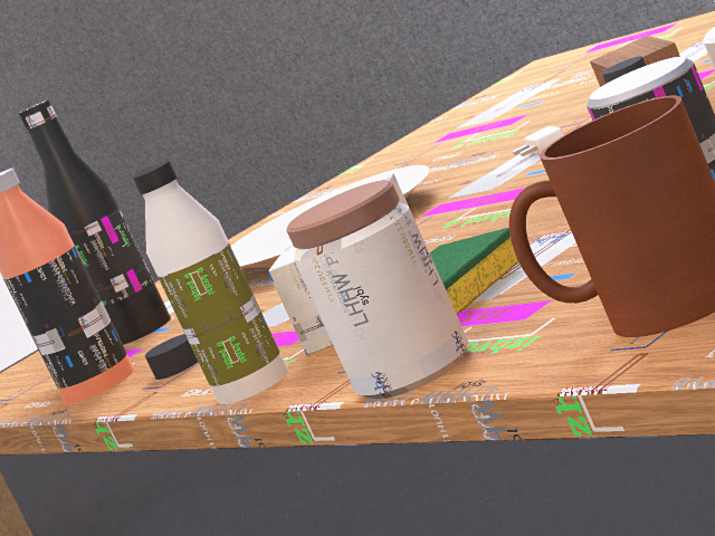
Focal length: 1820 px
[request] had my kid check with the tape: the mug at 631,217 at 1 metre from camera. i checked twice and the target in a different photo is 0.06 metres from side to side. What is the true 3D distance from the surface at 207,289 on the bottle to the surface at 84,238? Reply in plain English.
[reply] I get 0.4 metres.
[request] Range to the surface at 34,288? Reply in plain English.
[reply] That's 1.48 metres.
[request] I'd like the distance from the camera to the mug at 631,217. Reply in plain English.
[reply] It's 1 metre, as stated.
